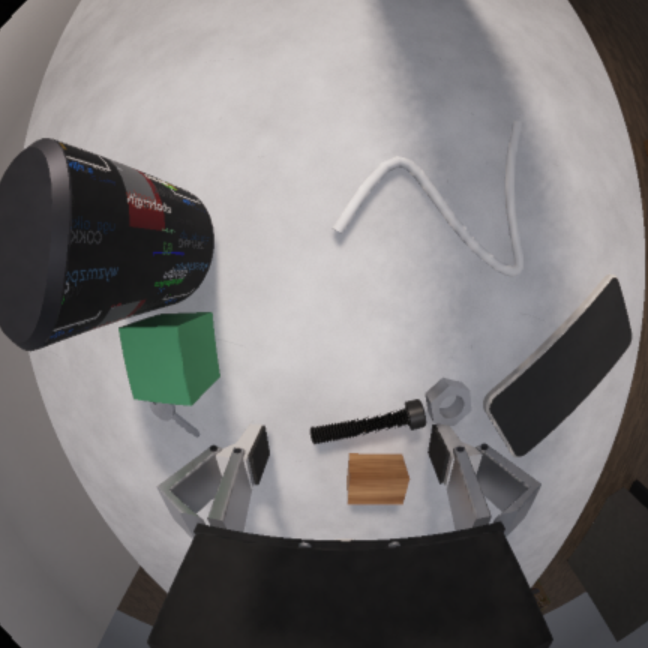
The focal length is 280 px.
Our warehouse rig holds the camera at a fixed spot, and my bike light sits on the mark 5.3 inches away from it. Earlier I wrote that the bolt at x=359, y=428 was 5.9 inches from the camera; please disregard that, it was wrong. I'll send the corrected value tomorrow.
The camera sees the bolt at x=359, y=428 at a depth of 6.3 inches.
